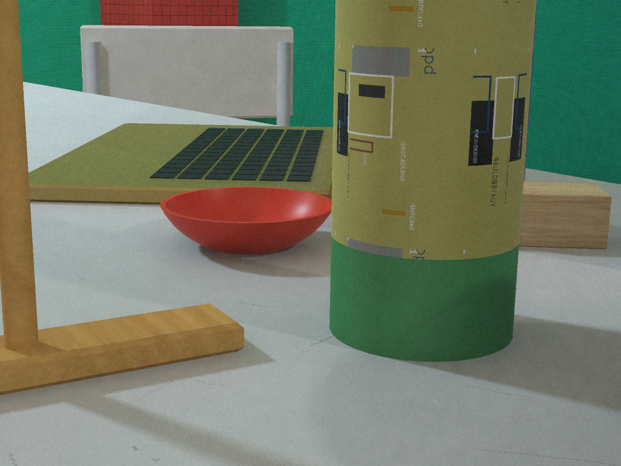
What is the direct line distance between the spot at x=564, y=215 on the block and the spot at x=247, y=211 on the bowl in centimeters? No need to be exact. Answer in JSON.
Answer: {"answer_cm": 18}
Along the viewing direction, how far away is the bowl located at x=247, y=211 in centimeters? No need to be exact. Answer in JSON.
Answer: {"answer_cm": 55}
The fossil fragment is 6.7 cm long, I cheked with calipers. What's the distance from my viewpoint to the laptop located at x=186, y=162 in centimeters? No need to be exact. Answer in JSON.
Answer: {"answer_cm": 70}
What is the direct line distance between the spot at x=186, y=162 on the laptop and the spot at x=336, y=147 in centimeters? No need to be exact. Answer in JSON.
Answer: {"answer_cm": 36}
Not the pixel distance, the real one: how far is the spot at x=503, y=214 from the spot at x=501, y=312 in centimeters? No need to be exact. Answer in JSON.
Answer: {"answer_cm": 4}
